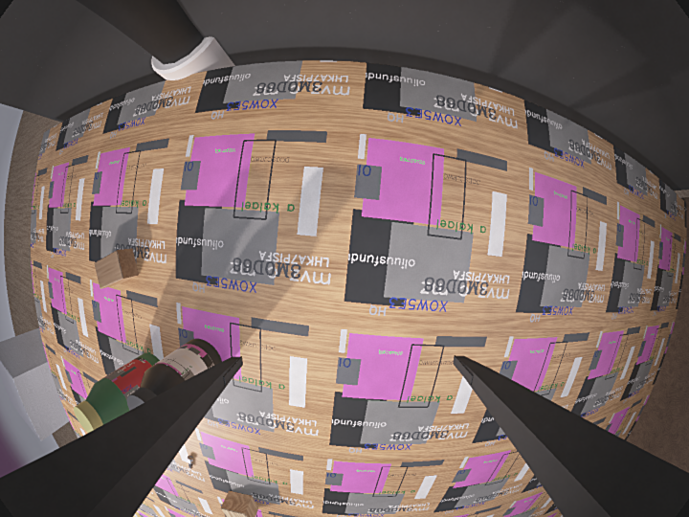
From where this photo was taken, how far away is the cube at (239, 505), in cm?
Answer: Roughly 21.8 cm
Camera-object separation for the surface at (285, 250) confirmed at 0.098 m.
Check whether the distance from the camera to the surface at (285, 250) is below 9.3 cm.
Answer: No
